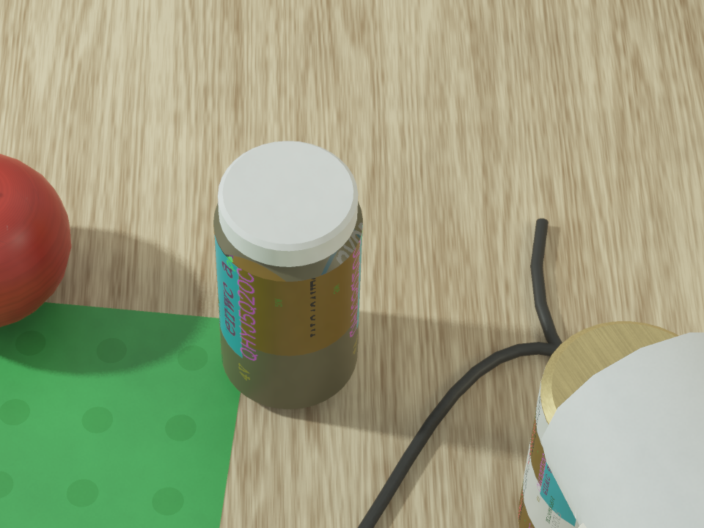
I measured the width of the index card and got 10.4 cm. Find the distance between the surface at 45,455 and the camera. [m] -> 0.888
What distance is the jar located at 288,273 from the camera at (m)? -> 0.818
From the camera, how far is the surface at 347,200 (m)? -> 0.819
